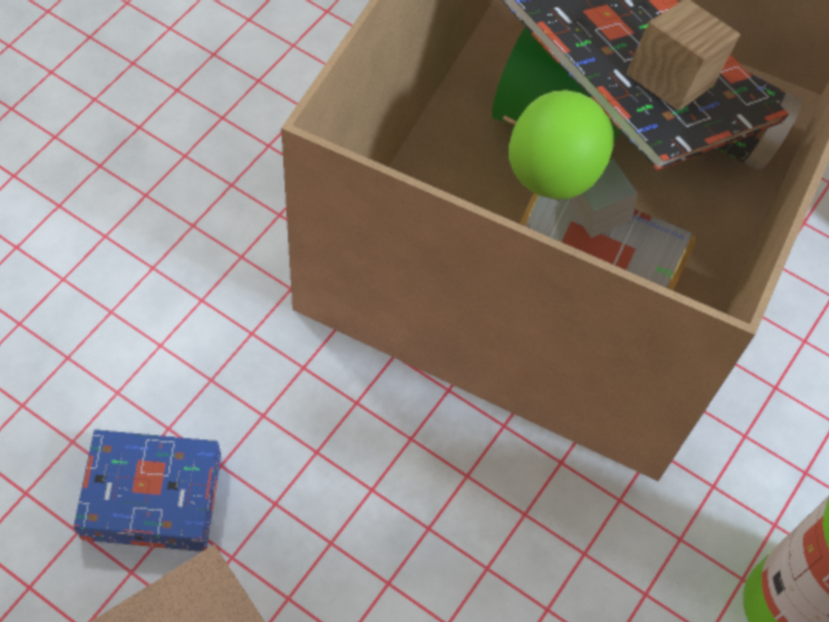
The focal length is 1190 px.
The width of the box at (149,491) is 9.1 centimetres.
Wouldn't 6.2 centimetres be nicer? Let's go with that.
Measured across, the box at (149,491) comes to 9.1 centimetres.
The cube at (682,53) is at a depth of 77.8 centimetres.
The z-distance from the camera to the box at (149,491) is 81.3 centimetres.
